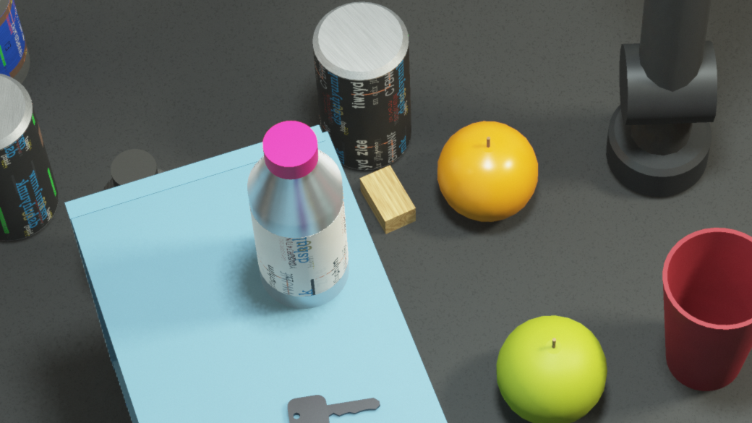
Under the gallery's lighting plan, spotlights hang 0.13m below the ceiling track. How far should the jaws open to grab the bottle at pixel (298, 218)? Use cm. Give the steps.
Depth ≈ 123.9 cm
Edges: (252, 219), (344, 209)
Size in the image = √((344 - 252)² + (219 - 209)²) = 93 px
Focal length ≈ 2190 px
Real size = depth · size in the image / focal length = 123.9 · 93 / 2190 = 5.3 cm
